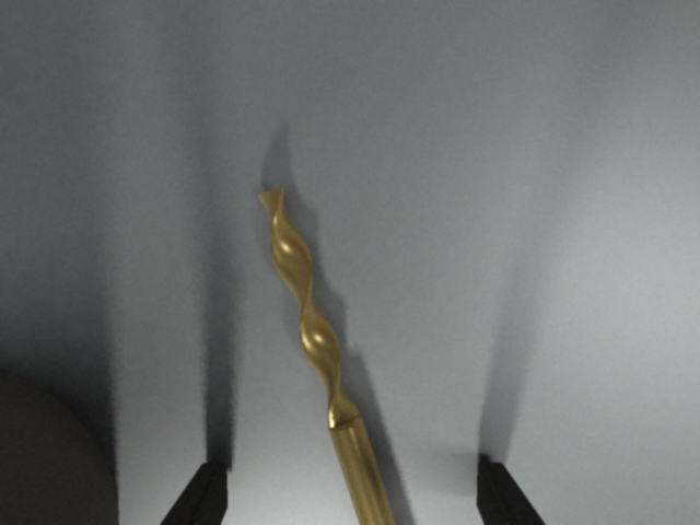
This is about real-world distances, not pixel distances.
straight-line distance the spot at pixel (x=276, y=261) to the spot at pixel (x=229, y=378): 3.4 centimetres
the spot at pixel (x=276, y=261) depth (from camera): 13 centimetres
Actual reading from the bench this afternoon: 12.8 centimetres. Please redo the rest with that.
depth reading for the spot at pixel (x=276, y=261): 12.8 centimetres
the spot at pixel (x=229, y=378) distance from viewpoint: 13.7 centimetres
